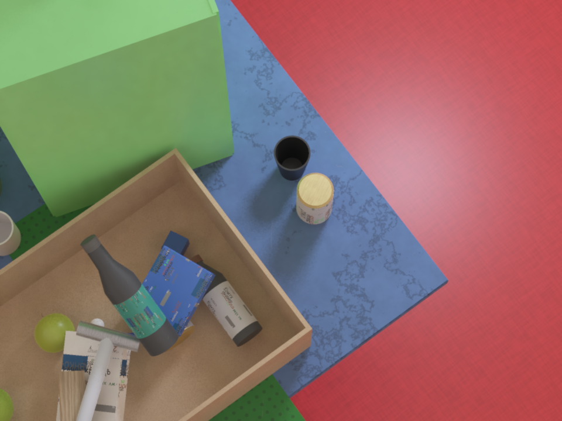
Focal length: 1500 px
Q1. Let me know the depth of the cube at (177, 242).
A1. 272 centimeters

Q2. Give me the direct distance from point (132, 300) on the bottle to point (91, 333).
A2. 12 centimeters

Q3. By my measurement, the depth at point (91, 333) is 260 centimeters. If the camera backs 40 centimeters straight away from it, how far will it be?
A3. 300 centimeters

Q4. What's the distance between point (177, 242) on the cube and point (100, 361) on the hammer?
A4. 28 centimeters

